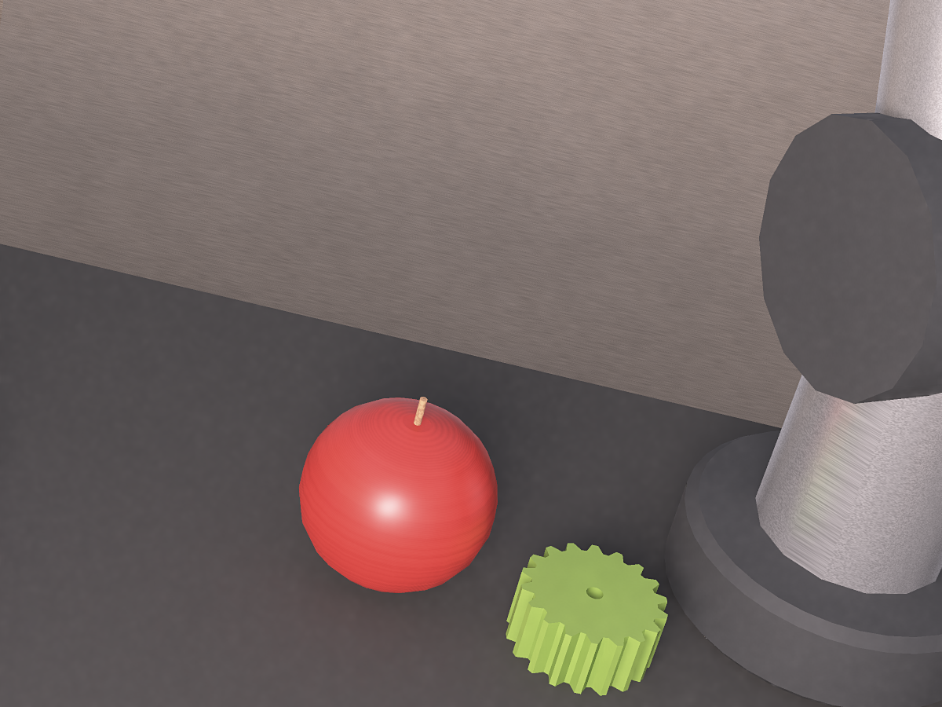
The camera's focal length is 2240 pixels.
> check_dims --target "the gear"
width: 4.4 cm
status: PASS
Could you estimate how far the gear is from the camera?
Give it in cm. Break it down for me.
Physical size ≈ 4.4 cm (as stated)
Opposite edges: (514, 595), (657, 643)
Size in pixels = √((657 - 514)² + (643 - 595)²) = 151 px
Depth = focal length · physical size / size in pixels = 2240 · 4.4 / 151 = 65.3 cm
